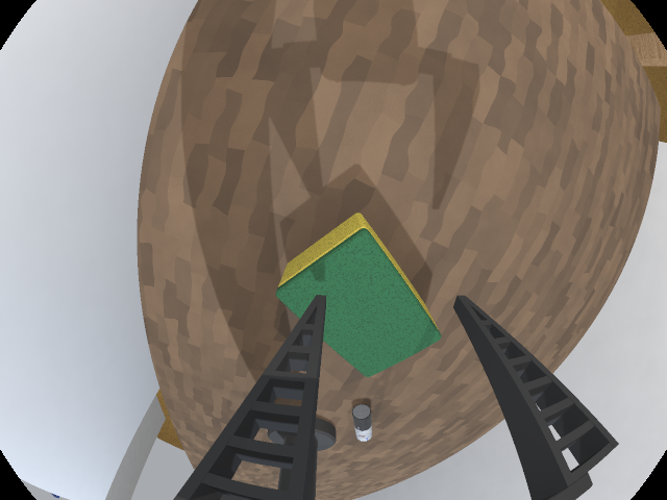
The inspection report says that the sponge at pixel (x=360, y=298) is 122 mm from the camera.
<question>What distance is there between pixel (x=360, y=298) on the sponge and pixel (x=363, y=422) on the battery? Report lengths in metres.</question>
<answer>0.174</answer>
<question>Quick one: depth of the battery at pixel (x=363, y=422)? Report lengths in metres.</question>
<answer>0.204</answer>
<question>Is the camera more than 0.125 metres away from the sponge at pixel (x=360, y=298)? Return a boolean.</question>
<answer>false</answer>
